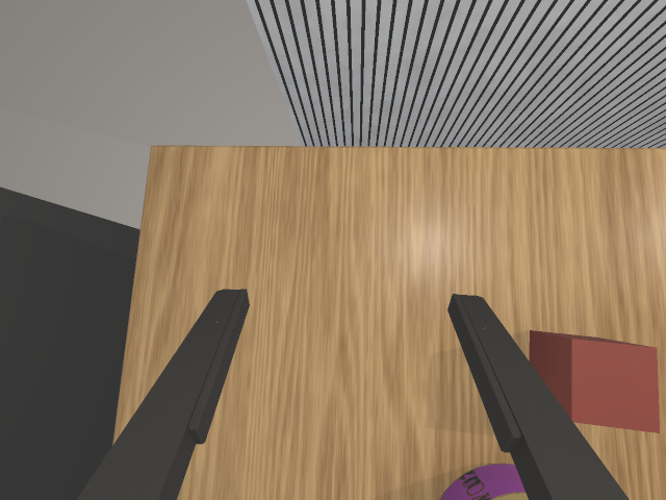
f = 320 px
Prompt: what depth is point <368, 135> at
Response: 766 millimeters

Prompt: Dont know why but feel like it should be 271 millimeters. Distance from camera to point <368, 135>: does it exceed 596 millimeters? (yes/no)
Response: yes

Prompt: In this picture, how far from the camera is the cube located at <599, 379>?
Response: 148 millimeters

